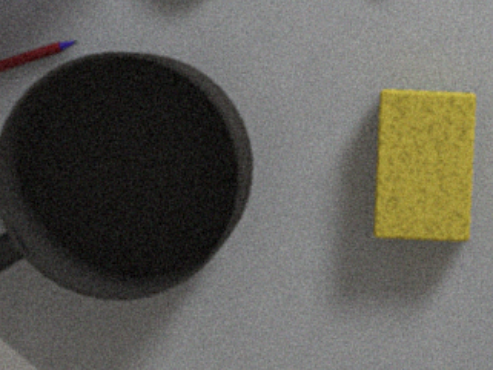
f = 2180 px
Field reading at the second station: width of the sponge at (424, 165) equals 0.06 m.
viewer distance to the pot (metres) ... 1.38
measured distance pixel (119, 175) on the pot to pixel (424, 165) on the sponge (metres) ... 0.2
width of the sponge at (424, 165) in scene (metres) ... 0.06
